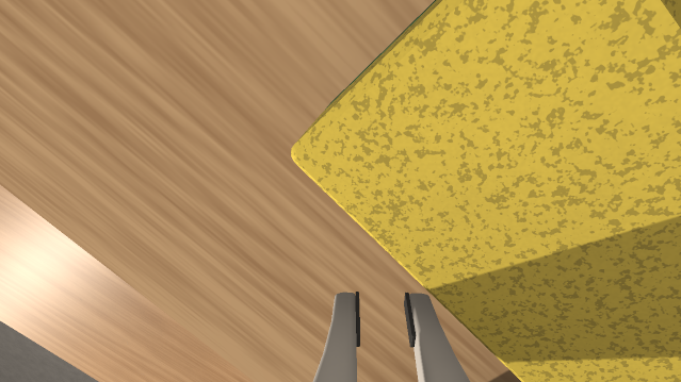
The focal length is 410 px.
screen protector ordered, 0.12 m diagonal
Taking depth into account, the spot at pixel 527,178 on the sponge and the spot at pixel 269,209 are 0.08 m apart.
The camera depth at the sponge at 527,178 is 0.07 m.
